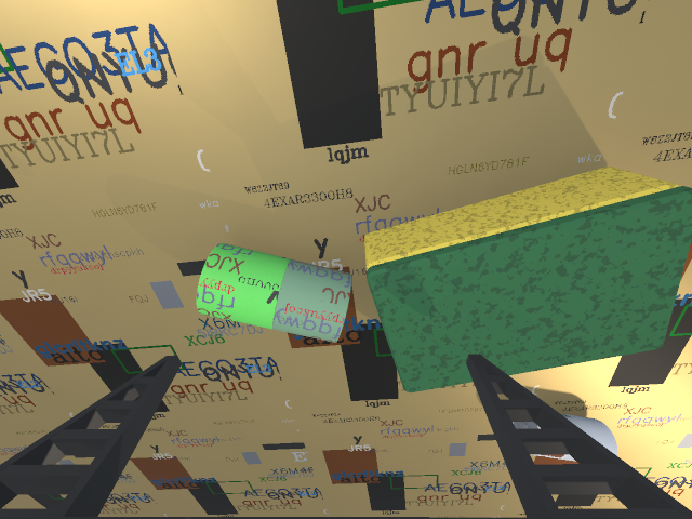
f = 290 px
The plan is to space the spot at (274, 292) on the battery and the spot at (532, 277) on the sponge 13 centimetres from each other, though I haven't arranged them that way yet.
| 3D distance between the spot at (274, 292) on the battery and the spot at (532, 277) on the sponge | 9.7 centimetres |
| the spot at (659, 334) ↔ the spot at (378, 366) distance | 12.7 centimetres |
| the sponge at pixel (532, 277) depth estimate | 10.3 centimetres |
